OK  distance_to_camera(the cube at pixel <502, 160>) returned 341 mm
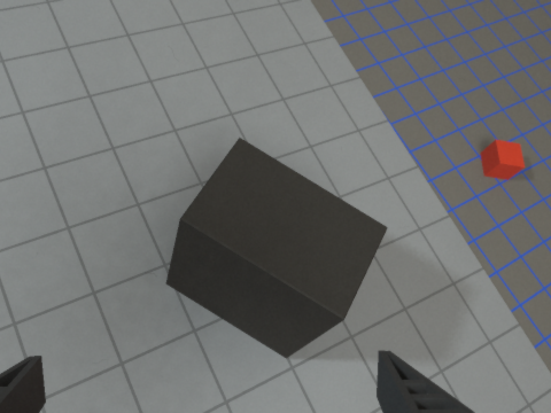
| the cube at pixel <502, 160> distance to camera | 341 mm. |
